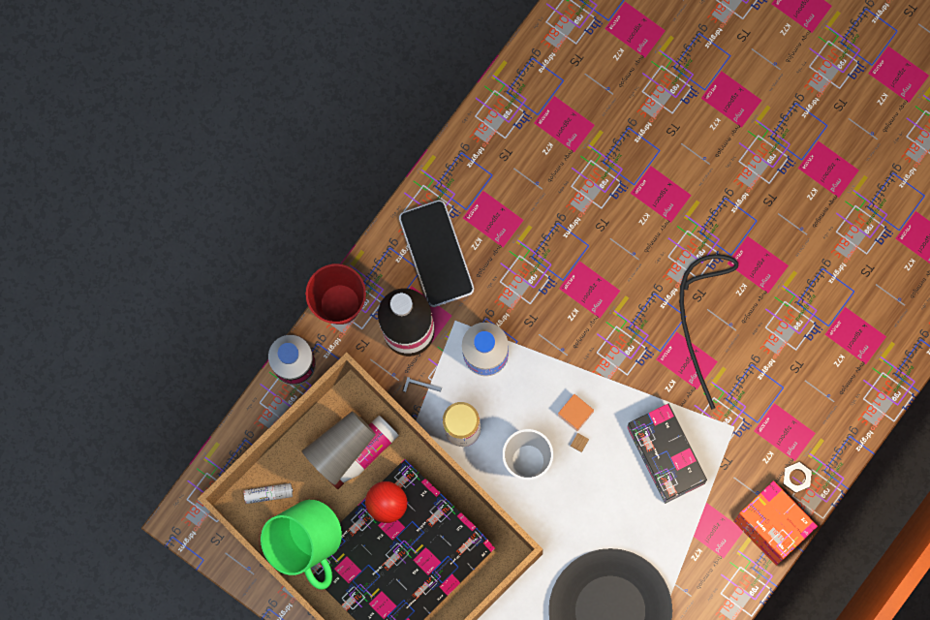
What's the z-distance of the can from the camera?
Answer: Approx. 5.16 m.
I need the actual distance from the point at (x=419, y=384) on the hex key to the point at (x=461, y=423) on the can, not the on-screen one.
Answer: Approx. 0.16 m.
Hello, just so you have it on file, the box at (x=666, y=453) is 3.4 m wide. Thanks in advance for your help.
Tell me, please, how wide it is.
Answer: Roughly 0.07 m. The 3.4 m figure must have the wrong number or unit.
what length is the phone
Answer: Approx. 0.15 m.
